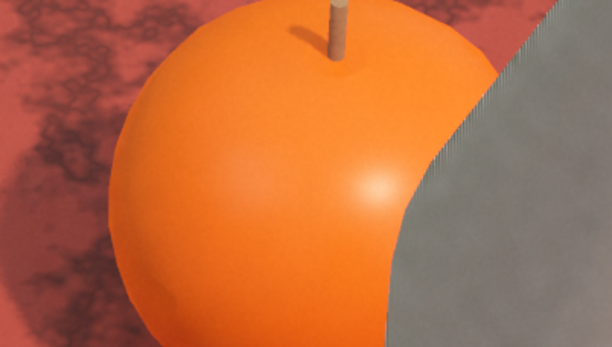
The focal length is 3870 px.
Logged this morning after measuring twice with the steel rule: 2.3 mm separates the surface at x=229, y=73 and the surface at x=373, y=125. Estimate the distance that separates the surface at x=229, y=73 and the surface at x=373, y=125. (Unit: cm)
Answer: It looks closer to 2.3 centimeters, so I'd double-check that 2.3 mm.
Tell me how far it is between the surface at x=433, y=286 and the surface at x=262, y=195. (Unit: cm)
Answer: 21.1 centimeters
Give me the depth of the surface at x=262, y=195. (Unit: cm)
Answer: 53.4 centimeters
